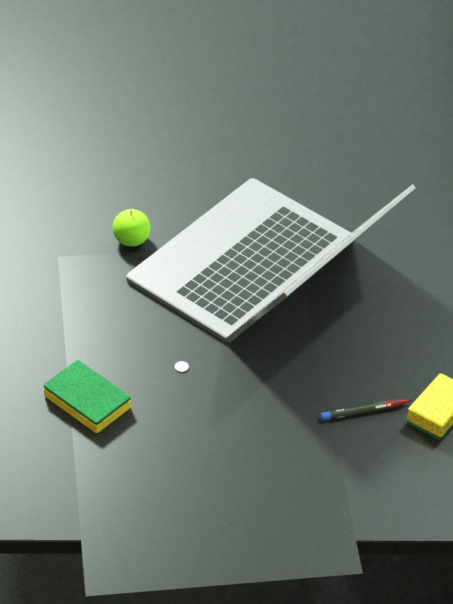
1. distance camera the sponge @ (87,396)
The camera is 2.89 m from the sponge @ (87,396).
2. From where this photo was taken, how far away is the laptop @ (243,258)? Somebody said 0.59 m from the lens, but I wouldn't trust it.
Estimated at 3.12 m.
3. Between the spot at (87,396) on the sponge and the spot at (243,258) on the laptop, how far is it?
roughly 0.39 m
